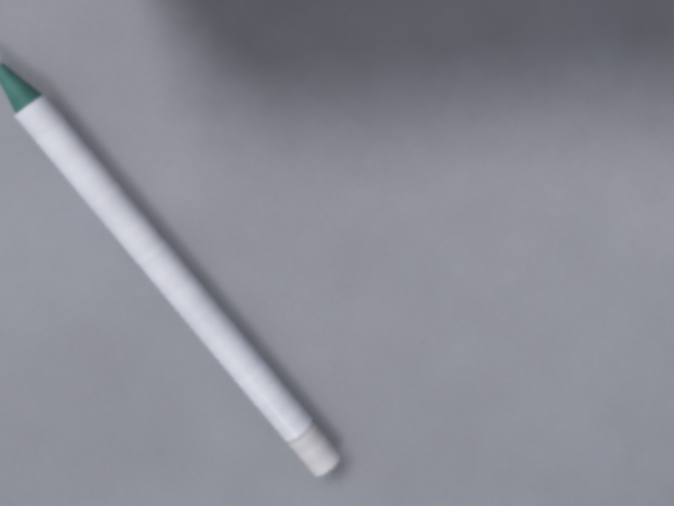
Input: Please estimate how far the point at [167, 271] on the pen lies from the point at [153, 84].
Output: 1.6 inches
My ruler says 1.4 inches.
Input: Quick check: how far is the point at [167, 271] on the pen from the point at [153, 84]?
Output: 1.4 inches
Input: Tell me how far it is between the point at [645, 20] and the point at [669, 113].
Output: 0.7 inches
